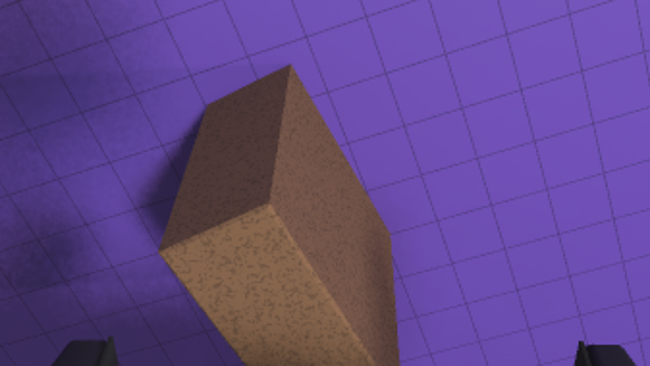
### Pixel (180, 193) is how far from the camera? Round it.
21 cm

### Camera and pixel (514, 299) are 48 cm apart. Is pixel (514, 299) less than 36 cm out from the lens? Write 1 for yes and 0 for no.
0

